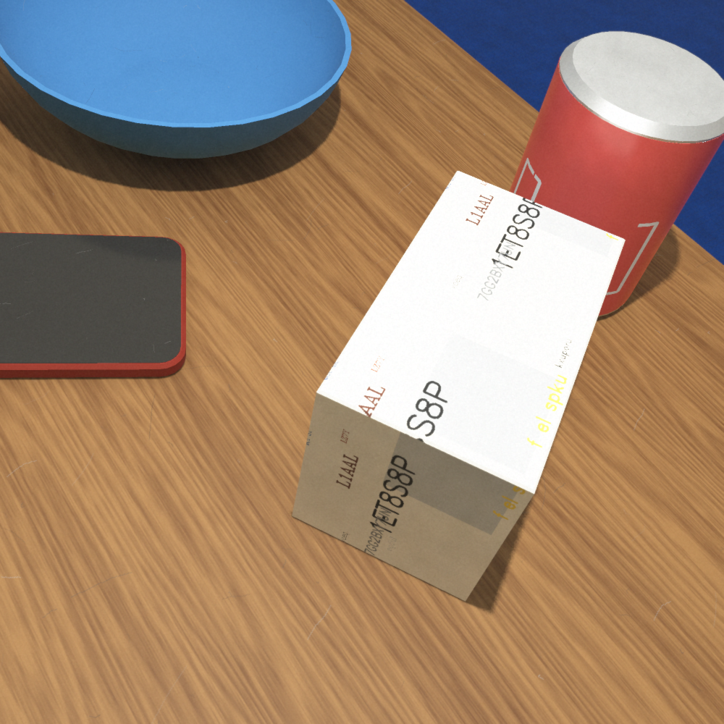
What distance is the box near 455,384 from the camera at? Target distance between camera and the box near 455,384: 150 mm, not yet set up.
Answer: about 258 mm
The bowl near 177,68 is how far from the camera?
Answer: about 467 mm
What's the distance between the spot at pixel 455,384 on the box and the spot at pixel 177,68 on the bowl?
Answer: about 302 mm
